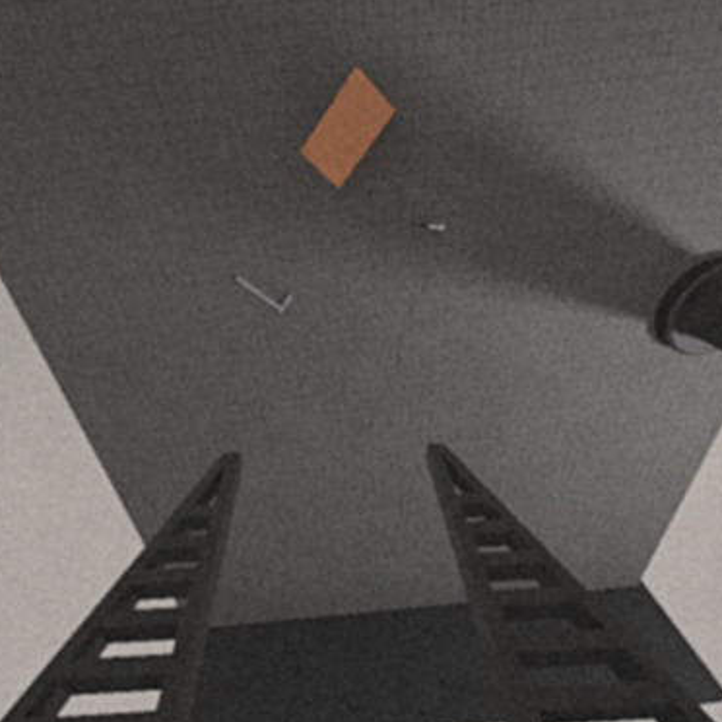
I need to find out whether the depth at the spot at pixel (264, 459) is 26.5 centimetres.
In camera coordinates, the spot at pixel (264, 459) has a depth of 44.6 centimetres.
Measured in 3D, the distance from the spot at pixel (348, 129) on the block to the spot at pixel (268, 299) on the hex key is 14.3 centimetres.
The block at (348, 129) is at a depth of 30.2 centimetres.
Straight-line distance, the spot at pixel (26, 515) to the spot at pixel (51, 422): 45.9 centimetres.
